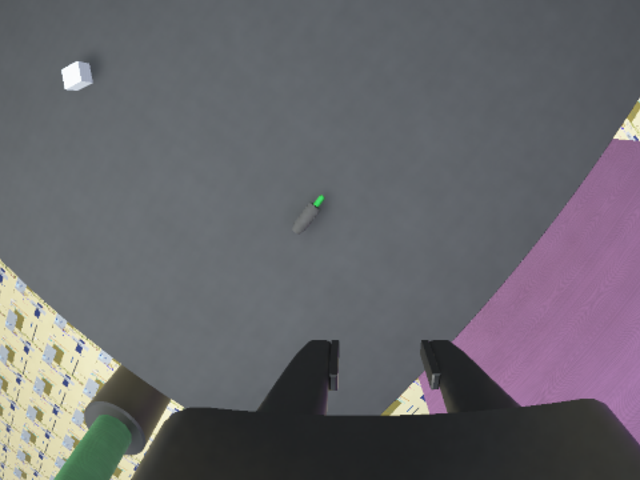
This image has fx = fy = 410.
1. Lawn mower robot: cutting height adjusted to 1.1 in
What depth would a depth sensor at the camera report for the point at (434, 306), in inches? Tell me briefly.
15.2 in or so.
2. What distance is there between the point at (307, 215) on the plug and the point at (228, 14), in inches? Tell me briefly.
roughly 7.8 in
